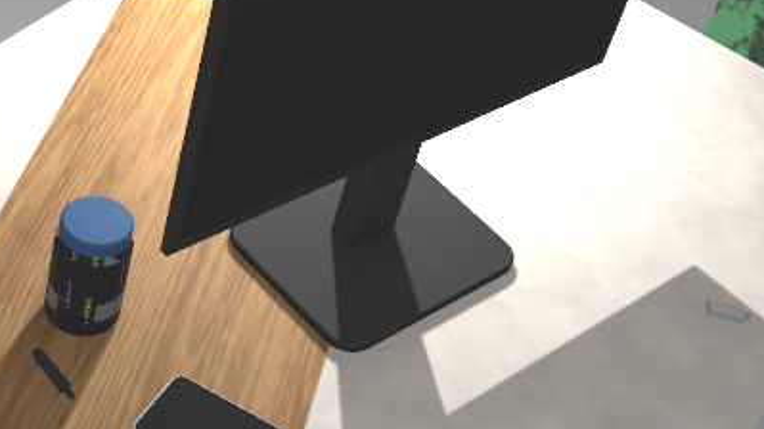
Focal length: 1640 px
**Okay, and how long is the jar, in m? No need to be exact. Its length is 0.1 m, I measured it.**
0.1

